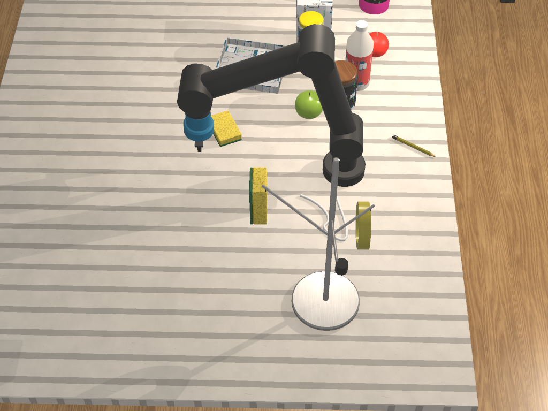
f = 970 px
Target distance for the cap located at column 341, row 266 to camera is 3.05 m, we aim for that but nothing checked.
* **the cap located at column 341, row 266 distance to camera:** 1.81 m
